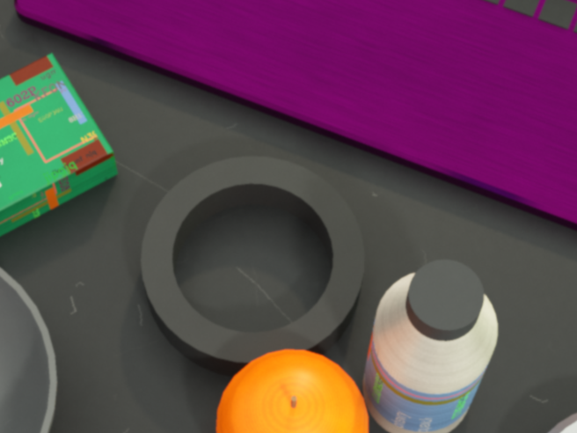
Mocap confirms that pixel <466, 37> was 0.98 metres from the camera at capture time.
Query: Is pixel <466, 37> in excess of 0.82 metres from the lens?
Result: Yes
